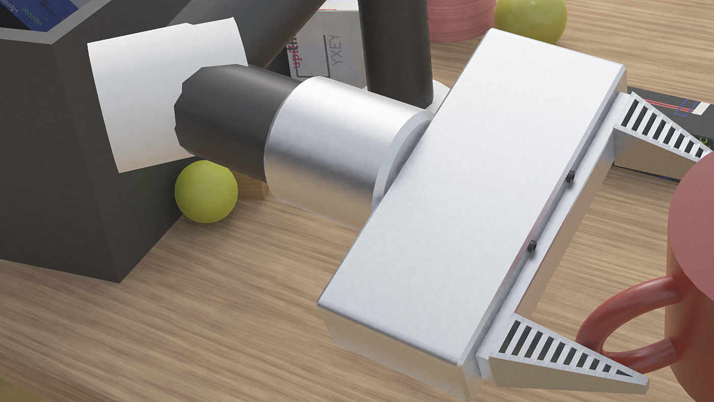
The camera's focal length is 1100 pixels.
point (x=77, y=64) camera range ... 636 mm
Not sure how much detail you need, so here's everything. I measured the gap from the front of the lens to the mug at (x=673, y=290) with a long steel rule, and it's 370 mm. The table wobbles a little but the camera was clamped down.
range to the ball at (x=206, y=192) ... 721 mm
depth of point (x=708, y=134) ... 702 mm
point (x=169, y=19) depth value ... 711 mm
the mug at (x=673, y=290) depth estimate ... 370 mm
